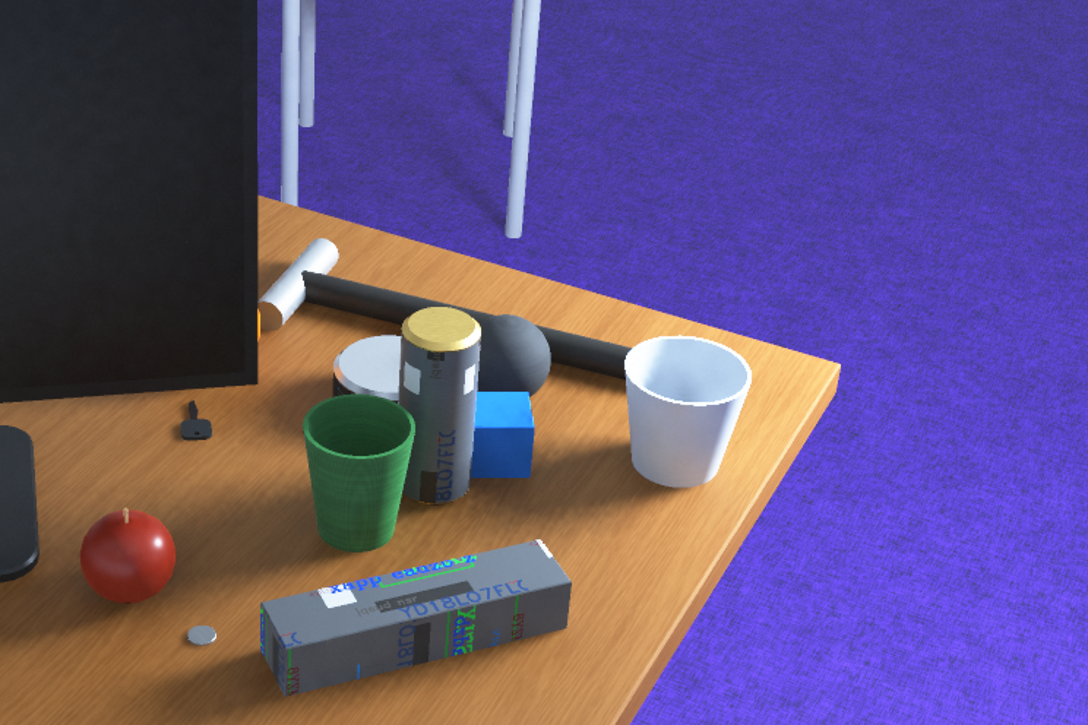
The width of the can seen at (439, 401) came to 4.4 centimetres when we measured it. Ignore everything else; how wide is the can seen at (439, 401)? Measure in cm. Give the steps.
Physical span = 4.4 cm, as given
Answer: 4.4 cm
